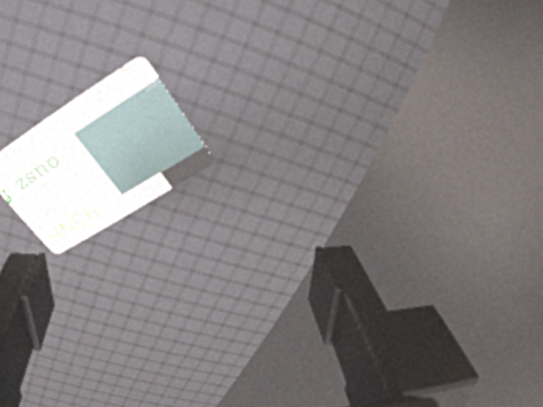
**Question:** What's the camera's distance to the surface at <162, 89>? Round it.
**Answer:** 18 cm

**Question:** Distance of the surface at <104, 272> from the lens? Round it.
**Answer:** 22 cm

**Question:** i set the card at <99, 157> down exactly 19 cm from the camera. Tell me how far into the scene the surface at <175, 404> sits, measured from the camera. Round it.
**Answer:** 28 cm

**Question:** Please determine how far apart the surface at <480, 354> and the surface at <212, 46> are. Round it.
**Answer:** 29 cm

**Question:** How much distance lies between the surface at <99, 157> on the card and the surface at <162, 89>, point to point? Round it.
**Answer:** 4 cm

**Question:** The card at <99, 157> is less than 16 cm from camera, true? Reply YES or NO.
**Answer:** NO

